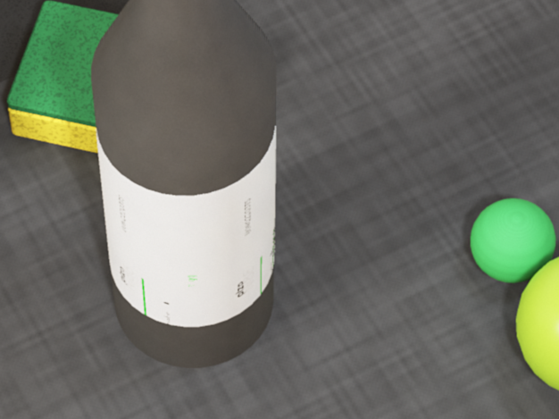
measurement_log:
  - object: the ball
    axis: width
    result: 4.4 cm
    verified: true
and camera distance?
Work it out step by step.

Physical span = 4.4 cm (from the question)
Opposite edges: (481, 269), (542, 211)
Span in the image = √((542 − 481)² + (269 − 211)²) = 84 px
Focal length ≈ 2370 px
Distance from the camera = focal length × physical span / span in the image = 2370 × 4.4 / 84 = 124.1 cm
